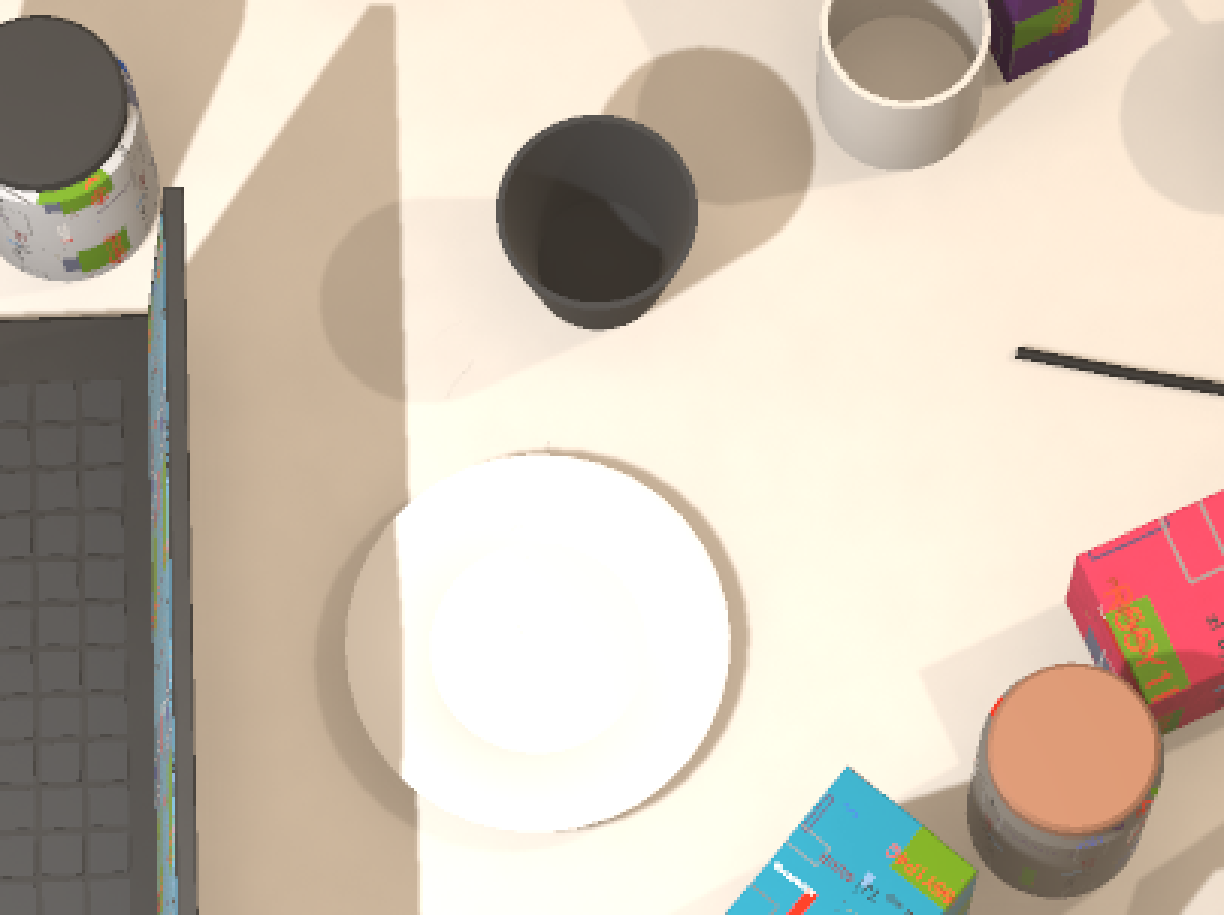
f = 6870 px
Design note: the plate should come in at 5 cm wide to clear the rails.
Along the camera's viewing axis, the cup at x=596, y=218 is 288 cm out.
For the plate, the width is 16 cm.
